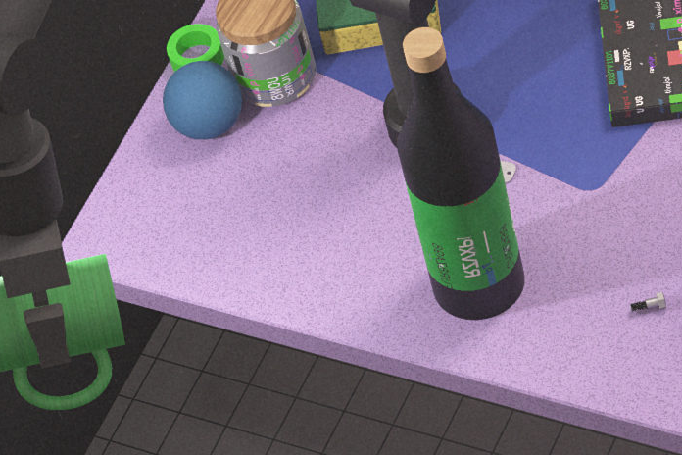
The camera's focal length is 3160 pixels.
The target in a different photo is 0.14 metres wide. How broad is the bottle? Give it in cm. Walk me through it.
Depth ≈ 246.0 cm
Edges: (405, 183), (500, 162)
Size in the image = √((500 − 405)² + (183 − 162)²) = 97 px
Real size = depth × size in the image / focal length = 246.0 × 97 / 3160 = 7.6 cm
